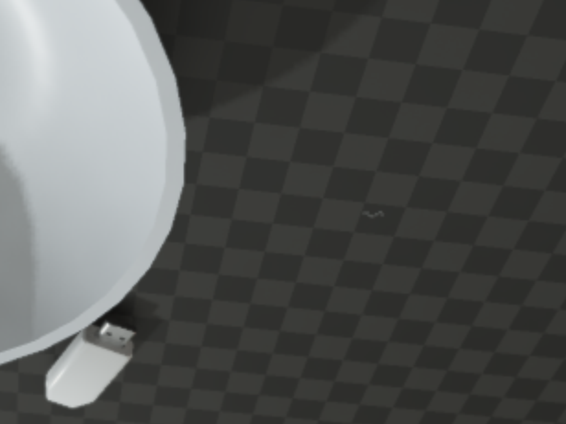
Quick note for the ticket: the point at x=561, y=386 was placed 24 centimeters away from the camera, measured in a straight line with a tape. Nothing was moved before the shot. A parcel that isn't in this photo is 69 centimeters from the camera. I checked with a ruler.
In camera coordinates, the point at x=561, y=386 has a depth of 24 centimeters.
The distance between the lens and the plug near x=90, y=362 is 21.3 centimeters.
